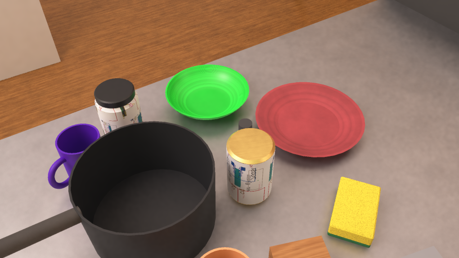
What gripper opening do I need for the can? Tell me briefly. The true width of the can is 0.07 meters.
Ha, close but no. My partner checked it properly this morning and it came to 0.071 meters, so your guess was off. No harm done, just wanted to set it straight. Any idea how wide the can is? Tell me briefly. The can measures 0.071 meters across.
